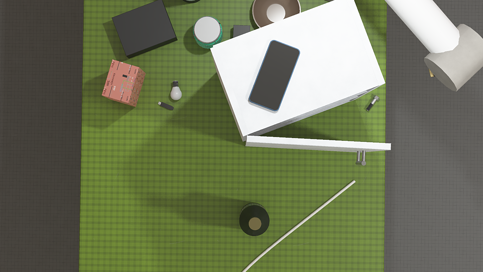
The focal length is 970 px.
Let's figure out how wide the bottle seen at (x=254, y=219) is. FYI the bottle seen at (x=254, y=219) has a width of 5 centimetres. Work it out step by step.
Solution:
Physical size ~ 5.0 cm (your figure)
Answer: 5.0 cm
